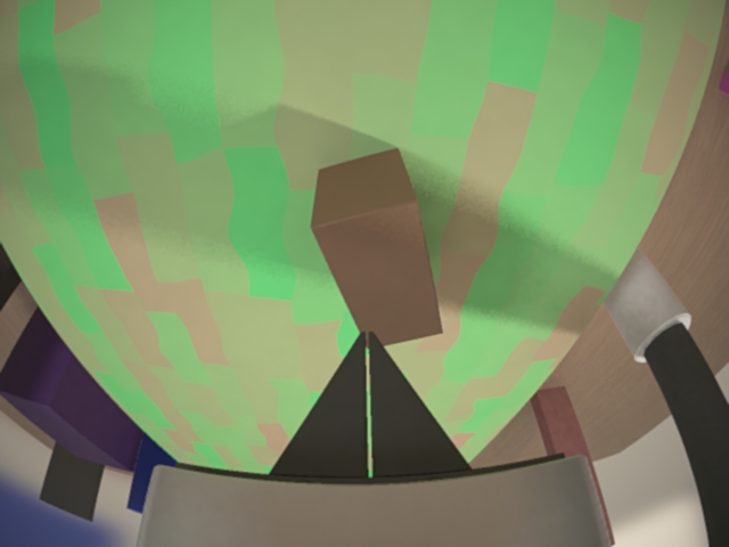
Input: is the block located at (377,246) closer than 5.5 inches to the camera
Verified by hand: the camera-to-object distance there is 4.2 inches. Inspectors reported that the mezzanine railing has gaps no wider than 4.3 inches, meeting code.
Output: Yes
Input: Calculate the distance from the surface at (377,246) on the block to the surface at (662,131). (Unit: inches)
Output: 6.1 inches
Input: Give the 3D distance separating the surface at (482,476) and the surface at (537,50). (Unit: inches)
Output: 5.3 inches
